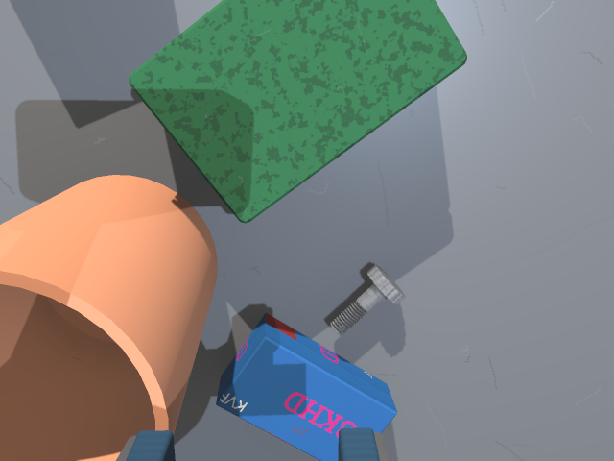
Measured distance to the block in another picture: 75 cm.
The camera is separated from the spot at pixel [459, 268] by 24 cm.
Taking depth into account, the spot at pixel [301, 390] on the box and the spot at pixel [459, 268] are 9 cm apart.
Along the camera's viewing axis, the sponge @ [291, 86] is 17 cm out.
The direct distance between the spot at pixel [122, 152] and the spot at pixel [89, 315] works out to 12 cm.
